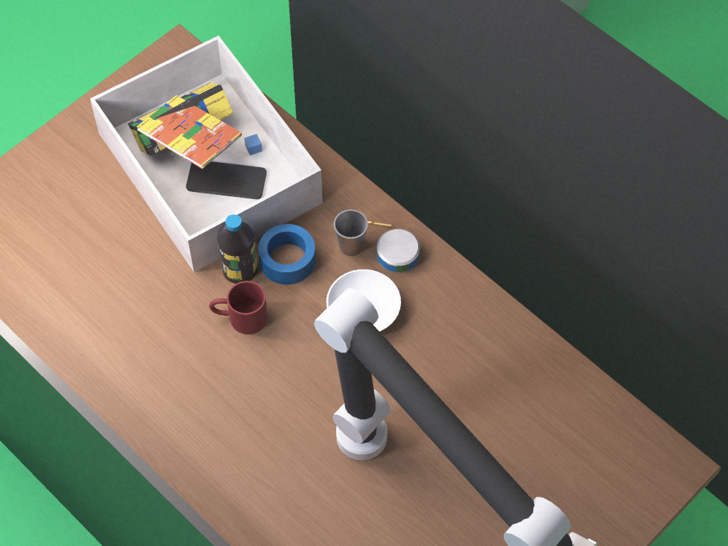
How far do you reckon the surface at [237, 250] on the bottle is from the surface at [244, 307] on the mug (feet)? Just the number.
0.4
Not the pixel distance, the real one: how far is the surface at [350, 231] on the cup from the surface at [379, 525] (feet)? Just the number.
2
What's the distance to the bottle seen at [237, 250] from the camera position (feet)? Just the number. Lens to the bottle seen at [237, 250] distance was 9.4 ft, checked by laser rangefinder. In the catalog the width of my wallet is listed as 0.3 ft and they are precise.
9.4
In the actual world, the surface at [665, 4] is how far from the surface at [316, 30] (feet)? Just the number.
4.3
